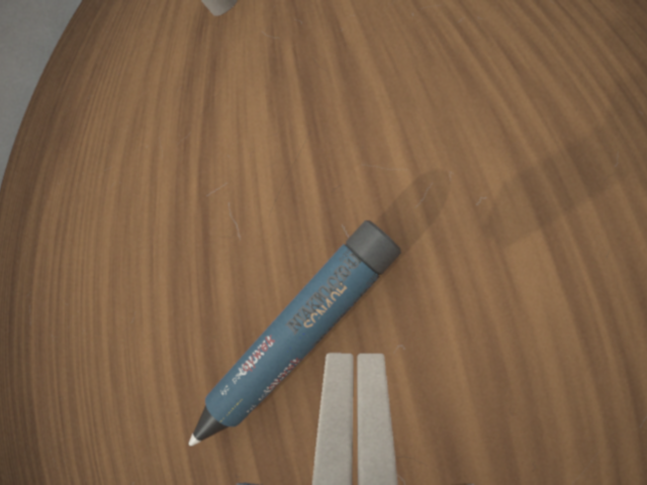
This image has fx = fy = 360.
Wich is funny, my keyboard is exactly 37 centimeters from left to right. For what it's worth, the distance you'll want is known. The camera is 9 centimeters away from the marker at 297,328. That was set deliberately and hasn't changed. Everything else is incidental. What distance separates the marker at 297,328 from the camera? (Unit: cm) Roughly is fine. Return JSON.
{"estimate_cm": 9}
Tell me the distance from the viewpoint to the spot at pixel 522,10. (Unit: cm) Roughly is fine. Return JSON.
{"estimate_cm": 10}
